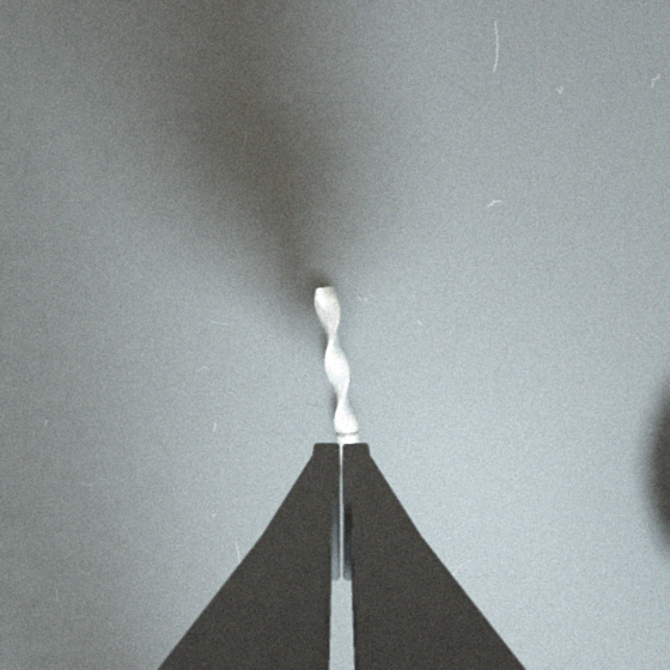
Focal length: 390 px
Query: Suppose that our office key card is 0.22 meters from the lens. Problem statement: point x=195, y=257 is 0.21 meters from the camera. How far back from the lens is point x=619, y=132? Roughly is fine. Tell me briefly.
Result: 0.18 meters from the camera.
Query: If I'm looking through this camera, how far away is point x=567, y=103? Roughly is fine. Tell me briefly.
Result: 0.18 meters from the camera.
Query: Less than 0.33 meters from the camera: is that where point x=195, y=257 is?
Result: yes
